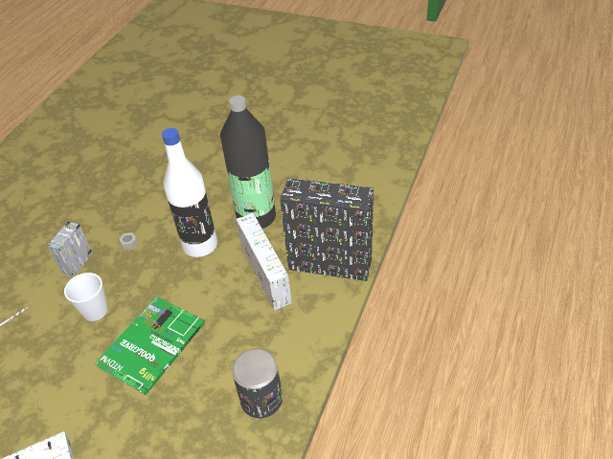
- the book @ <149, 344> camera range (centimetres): 119
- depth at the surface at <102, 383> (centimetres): 115
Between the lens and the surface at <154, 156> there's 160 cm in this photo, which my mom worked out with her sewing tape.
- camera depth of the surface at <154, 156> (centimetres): 160
